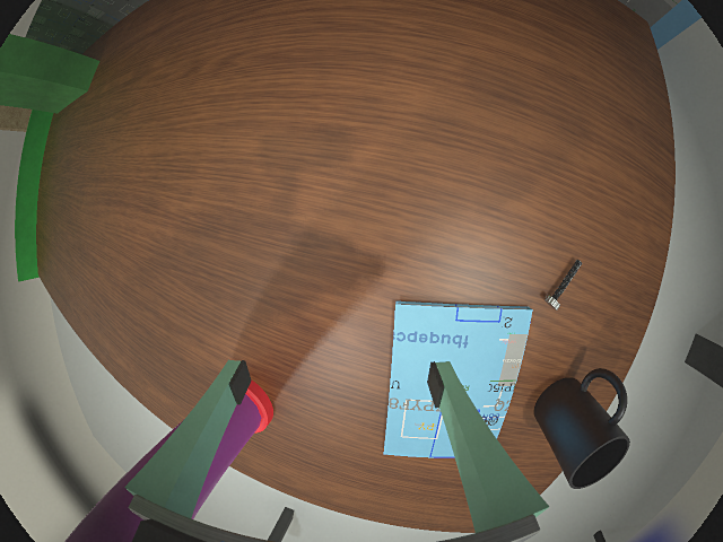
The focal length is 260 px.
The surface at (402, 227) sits 24 cm from the camera.
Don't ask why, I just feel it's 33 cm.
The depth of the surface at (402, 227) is 24 cm.
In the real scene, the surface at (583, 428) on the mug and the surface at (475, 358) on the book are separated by 14 cm, point to point.
